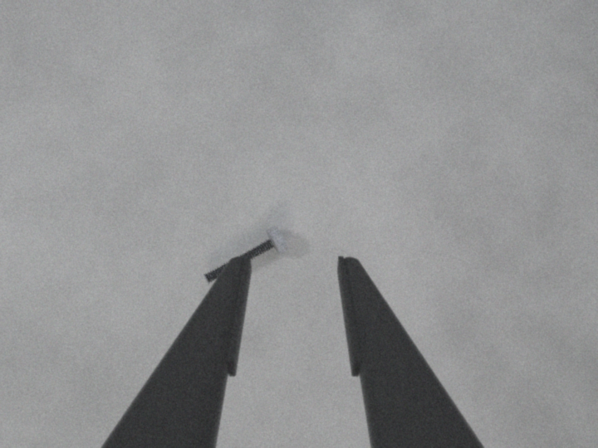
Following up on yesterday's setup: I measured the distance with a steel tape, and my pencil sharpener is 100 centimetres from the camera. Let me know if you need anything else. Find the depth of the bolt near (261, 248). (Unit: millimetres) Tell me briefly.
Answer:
Close to 194 mm.
